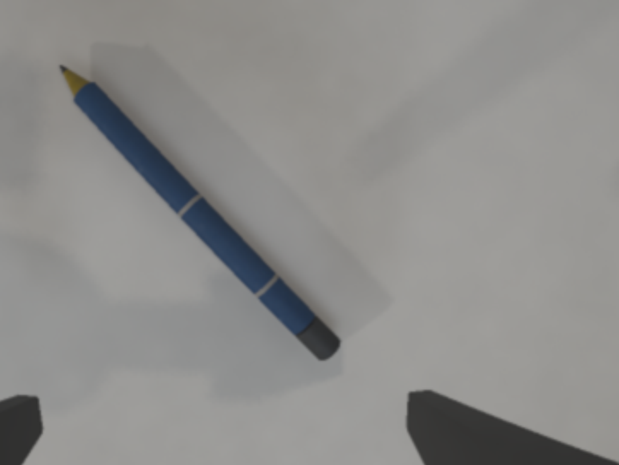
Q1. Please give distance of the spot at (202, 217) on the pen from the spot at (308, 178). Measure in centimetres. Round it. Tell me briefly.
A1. The distance is about 4 cm.

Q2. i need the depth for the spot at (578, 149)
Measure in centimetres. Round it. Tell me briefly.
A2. 17 cm, roughly.

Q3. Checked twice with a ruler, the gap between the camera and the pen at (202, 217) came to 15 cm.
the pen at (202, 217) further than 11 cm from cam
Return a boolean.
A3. True

